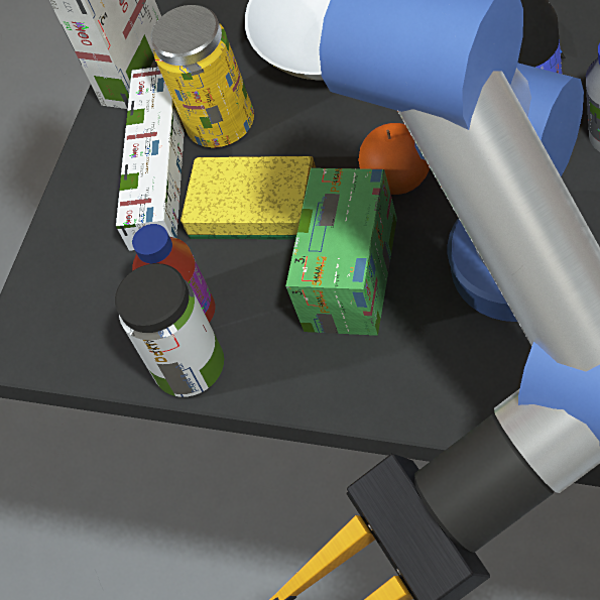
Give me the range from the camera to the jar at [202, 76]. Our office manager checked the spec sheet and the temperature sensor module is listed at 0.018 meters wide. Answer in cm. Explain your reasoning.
True size ≈ 6.5 cm
Edges: (168, 89), (236, 62)
Size in pixels = √((236 − 168)² + (89 − 62)²) = 73 px
Focal length ≈ 1370 px
Distance = focal length × true size / size in pixels = 1370 × 6.5 / 73 = 122.0 cm
